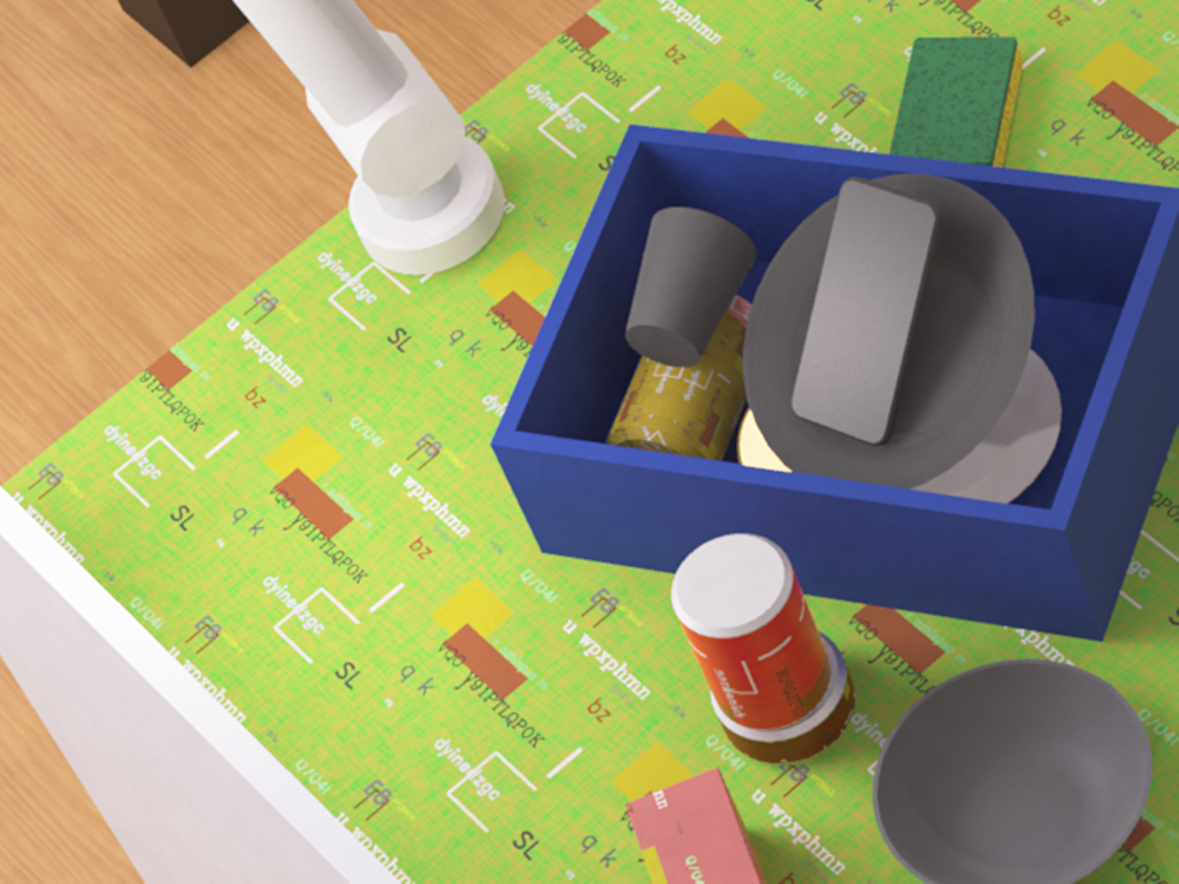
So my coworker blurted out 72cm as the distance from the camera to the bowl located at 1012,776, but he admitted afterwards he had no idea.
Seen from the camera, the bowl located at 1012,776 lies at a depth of 298cm.
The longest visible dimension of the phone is 16cm.
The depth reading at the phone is 307cm.
